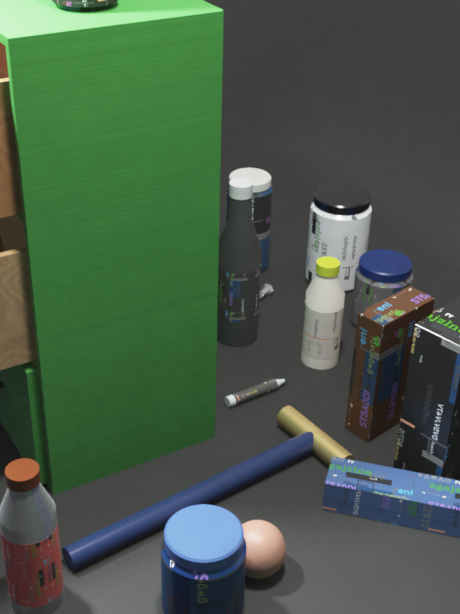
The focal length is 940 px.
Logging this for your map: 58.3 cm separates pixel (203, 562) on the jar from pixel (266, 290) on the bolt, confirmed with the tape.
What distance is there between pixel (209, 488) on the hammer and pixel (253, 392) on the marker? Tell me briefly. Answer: It comes to 18.2 cm.
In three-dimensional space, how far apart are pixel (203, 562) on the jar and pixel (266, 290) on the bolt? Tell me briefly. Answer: Using the given value, 58.3 cm.
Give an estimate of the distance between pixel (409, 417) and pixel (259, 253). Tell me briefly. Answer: 29.6 cm
